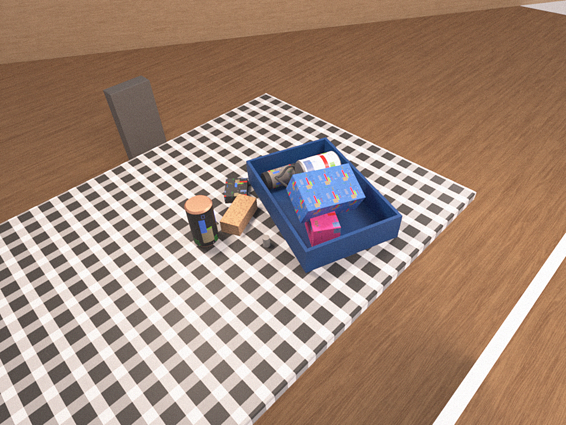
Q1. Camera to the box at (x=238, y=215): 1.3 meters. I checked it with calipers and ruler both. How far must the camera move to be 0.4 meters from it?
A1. 0.9 meters

